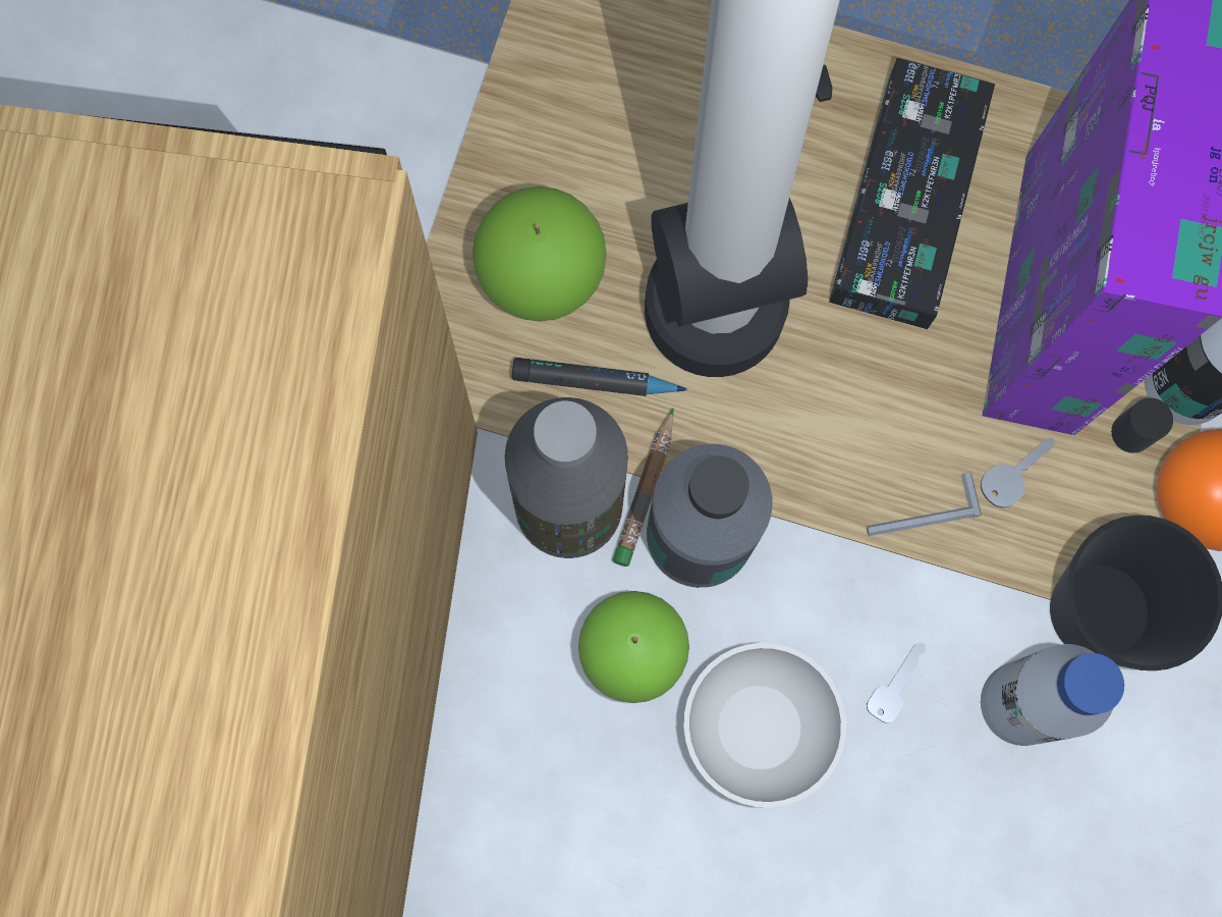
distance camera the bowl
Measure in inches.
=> 37.2
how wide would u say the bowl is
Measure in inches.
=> 3.5
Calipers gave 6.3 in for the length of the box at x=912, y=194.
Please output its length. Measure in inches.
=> 6.3
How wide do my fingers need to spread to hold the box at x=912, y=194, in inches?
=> 2.5
